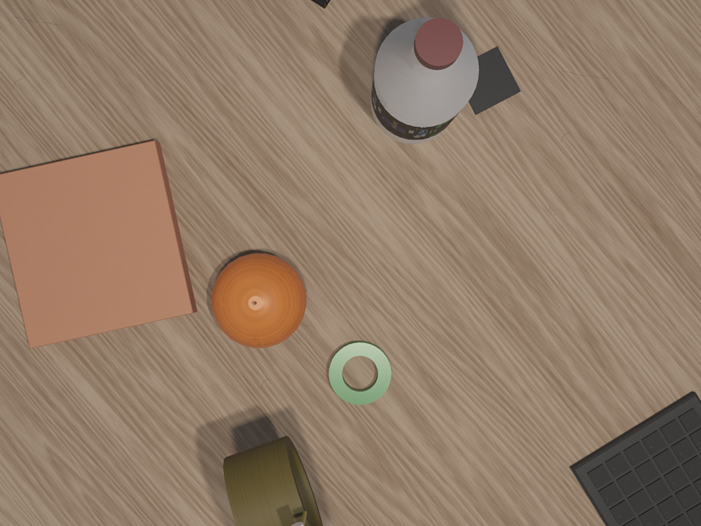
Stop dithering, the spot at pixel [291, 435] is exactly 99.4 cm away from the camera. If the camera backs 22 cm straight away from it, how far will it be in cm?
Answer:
It works out to 121.4 cm.
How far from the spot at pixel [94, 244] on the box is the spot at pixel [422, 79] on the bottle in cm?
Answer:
Straight line: 36.5 cm.
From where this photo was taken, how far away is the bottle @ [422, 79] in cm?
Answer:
The camera is 74.7 cm from the bottle @ [422, 79].
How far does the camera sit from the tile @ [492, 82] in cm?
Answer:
Depth: 98.3 cm.
